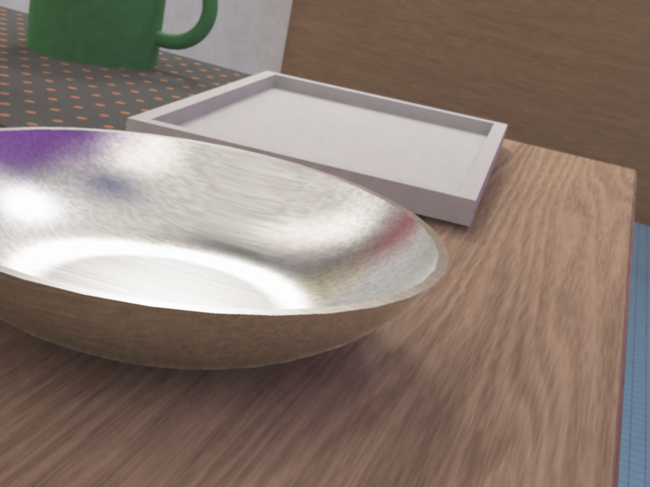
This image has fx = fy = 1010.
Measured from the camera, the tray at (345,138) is 21 inches away.
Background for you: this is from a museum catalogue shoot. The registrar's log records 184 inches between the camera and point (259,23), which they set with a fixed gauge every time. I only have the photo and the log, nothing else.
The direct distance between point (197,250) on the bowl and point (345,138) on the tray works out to 9 inches.
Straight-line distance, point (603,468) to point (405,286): 3 inches.
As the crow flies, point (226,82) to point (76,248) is 14 inches.
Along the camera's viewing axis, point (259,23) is 184 inches out.
